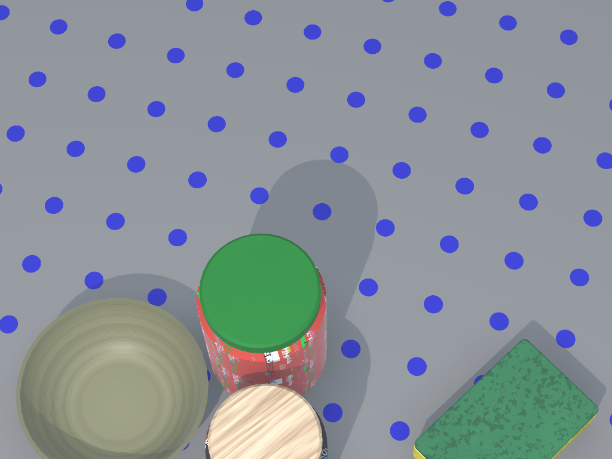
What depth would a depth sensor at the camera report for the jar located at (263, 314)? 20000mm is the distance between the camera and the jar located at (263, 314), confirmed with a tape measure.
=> 20000mm can't be right. It looks like about 901mm.
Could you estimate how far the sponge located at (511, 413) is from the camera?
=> 980mm
